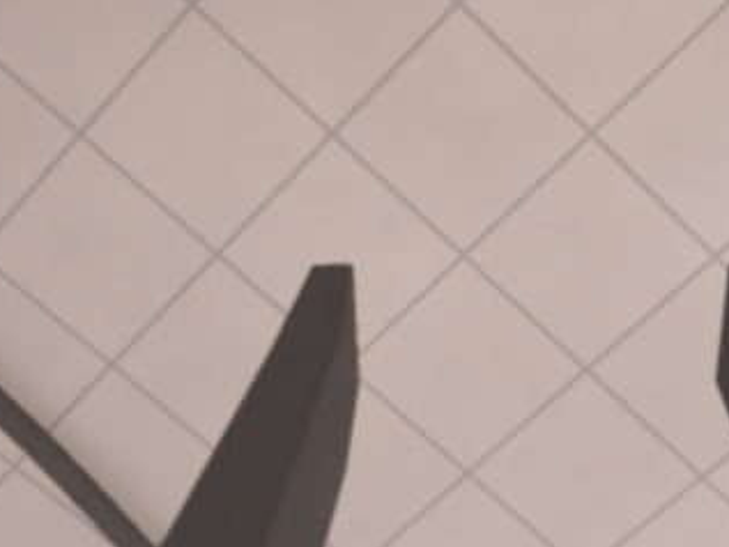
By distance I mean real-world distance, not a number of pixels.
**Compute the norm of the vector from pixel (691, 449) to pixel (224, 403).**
4 inches

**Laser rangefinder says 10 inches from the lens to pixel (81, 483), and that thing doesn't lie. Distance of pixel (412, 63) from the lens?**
8 inches

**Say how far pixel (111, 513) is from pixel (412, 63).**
5 inches

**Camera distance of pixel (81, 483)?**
10 inches

